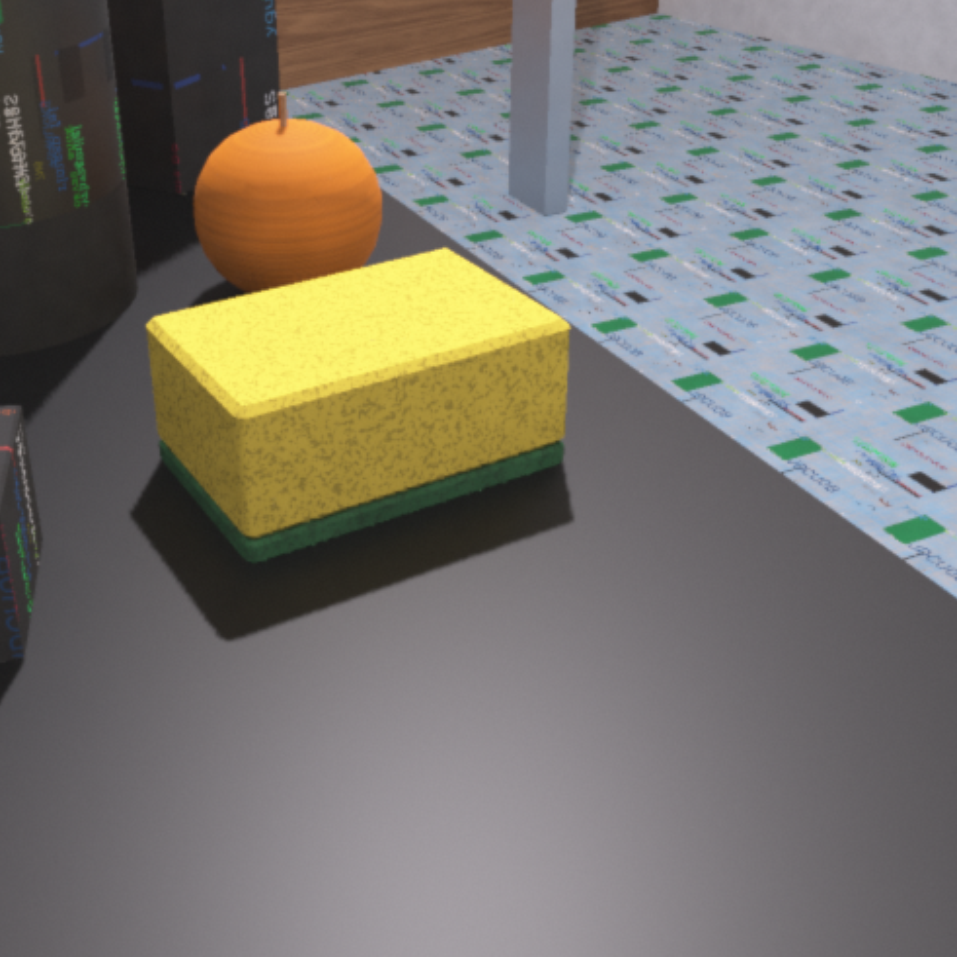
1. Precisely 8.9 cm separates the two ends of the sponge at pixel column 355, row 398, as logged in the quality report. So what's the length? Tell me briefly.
Along its longest axis, the sponge at pixel column 355, row 398 measures 8.9 cm.
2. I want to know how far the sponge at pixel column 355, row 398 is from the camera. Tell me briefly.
Along the camera's viewing axis, the sponge at pixel column 355, row 398 is 26.3 cm out.
